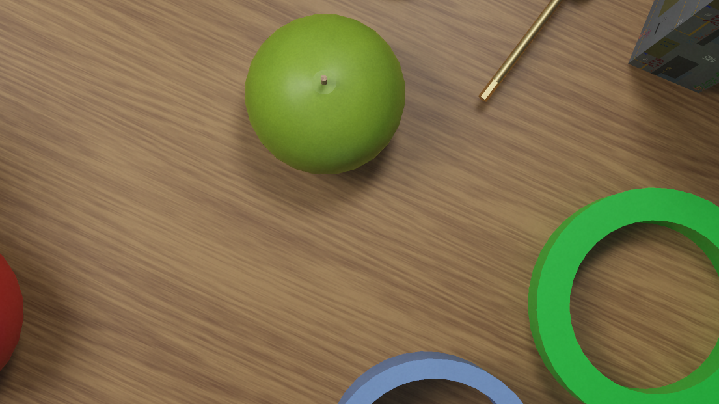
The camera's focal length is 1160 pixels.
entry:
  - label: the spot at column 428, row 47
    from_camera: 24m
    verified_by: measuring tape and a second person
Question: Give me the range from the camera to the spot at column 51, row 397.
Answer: Looks like 0.53m.

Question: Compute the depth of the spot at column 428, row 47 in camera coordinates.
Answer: It looks closer to 0.54m, so I'd double-check that 24m.

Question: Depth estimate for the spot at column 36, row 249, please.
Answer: Close to 0.53m.

